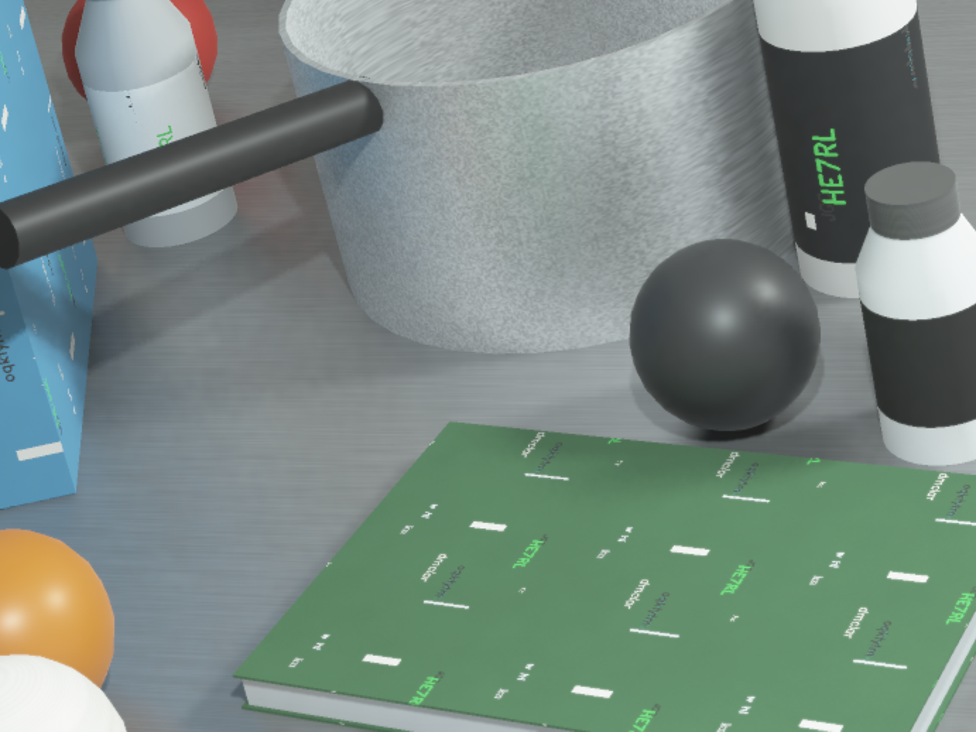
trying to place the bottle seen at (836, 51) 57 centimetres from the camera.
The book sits 90.5 centimetres from the camera.
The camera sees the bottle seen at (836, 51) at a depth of 103 centimetres.
